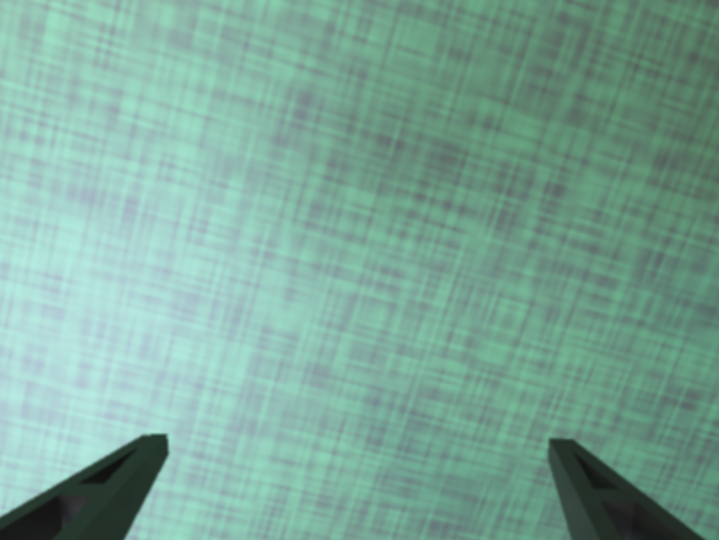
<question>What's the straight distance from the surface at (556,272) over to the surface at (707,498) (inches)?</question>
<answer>It comes to 3.8 inches.</answer>
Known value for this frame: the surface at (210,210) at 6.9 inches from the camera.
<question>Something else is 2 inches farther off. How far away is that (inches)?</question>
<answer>That would be 8.9 inches.</answer>
